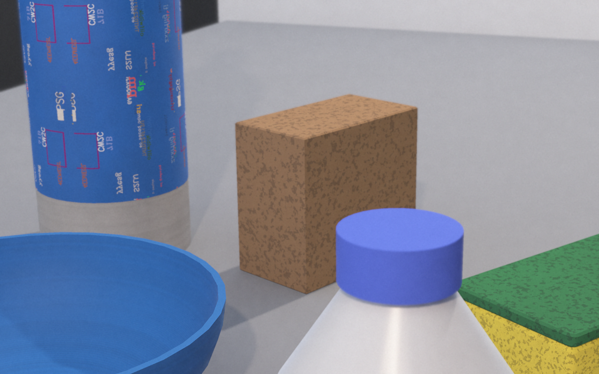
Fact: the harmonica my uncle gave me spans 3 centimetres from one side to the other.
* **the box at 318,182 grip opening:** 10.4 centimetres
